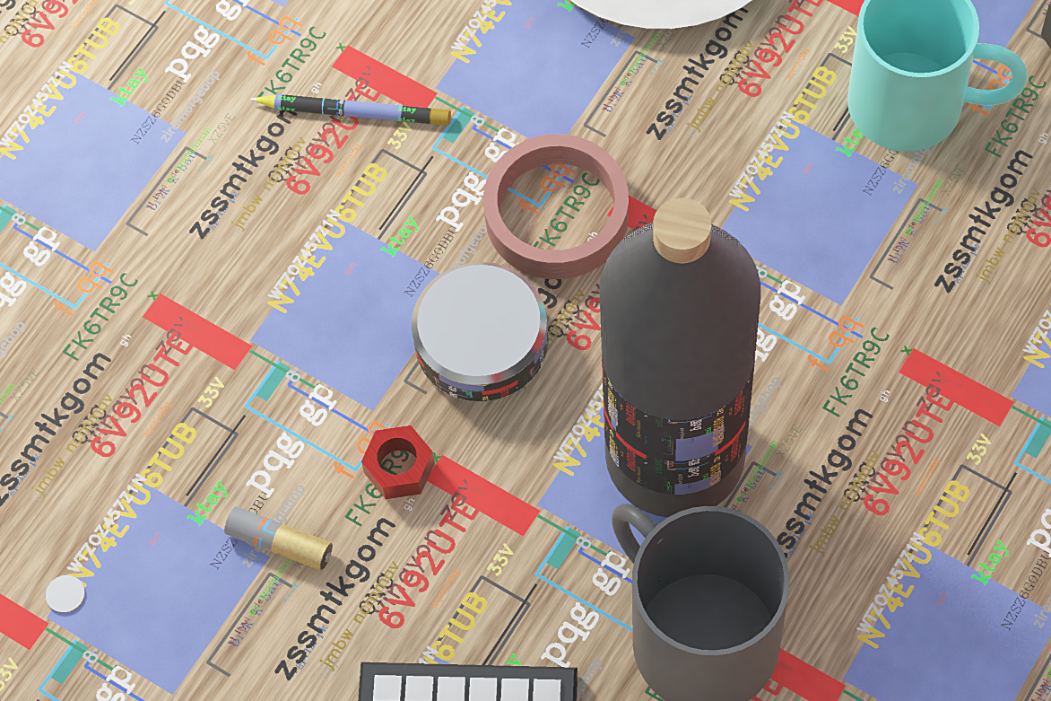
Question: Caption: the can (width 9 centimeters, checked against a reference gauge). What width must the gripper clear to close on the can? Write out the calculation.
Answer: Real size ≈ 9.0 cm (your figure)
There's nothing to calculate: the width is 9.0 cm.
